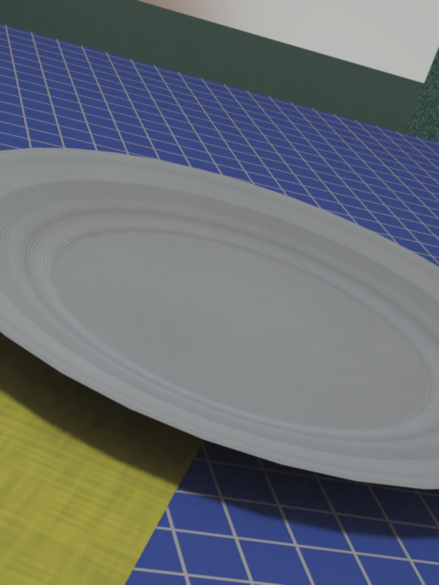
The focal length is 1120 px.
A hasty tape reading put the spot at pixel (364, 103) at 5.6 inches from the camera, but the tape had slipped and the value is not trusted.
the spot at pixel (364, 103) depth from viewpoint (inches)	169.4
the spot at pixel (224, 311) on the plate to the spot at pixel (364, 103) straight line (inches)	156
